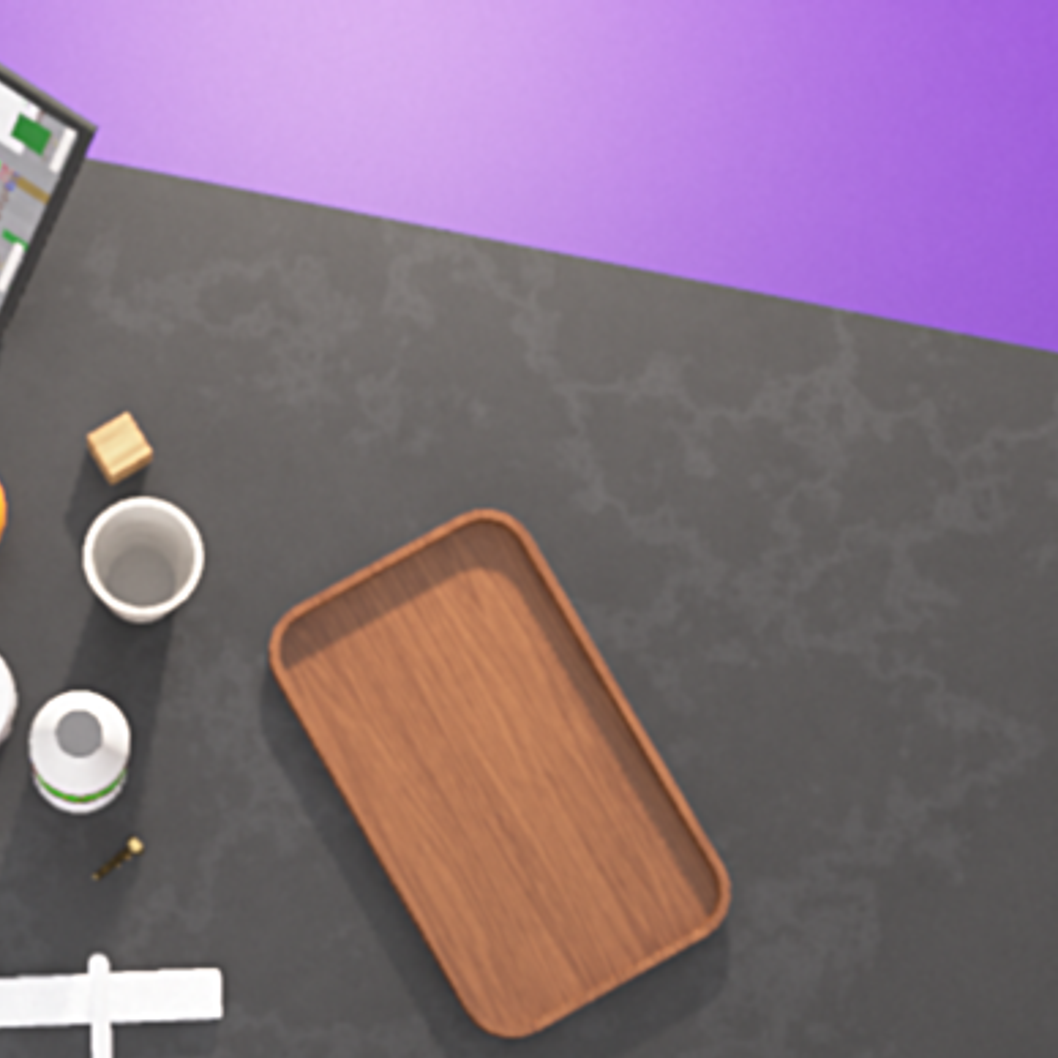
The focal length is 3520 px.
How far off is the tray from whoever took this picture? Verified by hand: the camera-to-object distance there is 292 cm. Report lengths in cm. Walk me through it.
Distance from the camera = 292.0 cm (from the question)
So the depth is 292.0 cm.
